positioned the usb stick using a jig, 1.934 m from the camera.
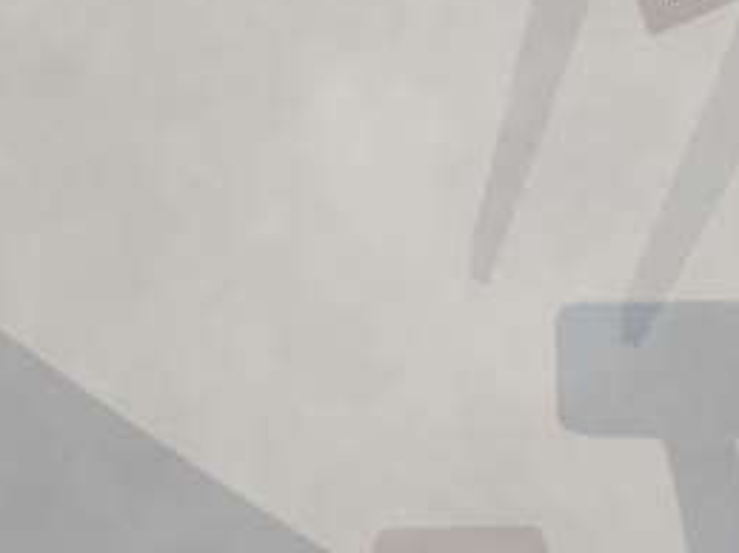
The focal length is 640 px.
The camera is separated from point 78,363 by 0.207 m.
